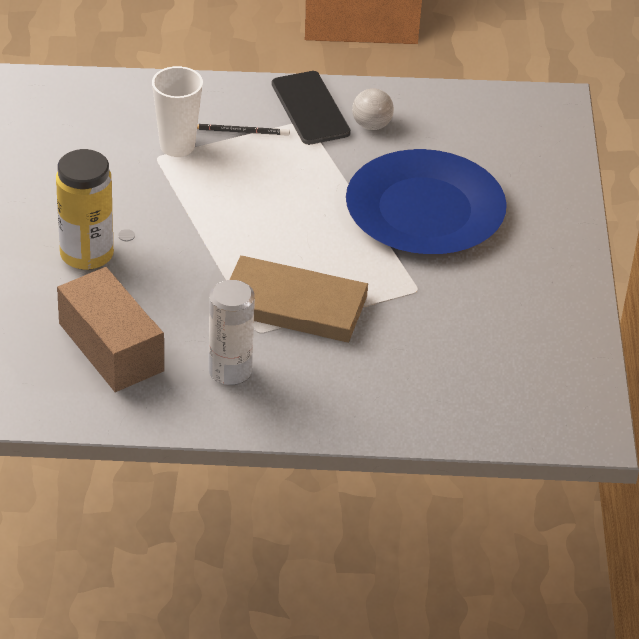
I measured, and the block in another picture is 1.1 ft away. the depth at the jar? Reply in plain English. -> The range from the camera to the jar is 8.7 ft.
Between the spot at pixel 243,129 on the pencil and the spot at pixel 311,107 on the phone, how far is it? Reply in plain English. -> Between the spot at pixel 311,107 on the phone and the spot at pixel 243,129 on the pencil, the distance is 0.3 ft.
